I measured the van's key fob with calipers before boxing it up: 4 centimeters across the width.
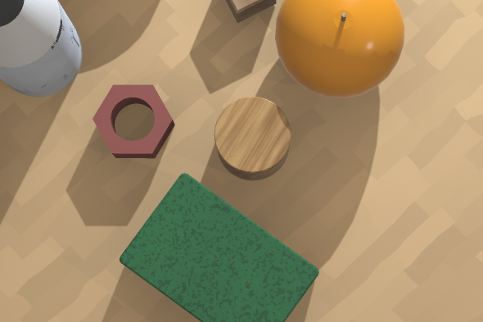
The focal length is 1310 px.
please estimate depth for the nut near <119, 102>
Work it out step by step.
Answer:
Real span: about 3.8 cm
Edges: (104, 138), (164, 104)
Apparent span = sqrt((164 - 104)^2 + (138 - 104)^2) = 69 px
Distance = focal length * real span / apparent span = 1310 * 3.8 / 69 = 72.1 cm
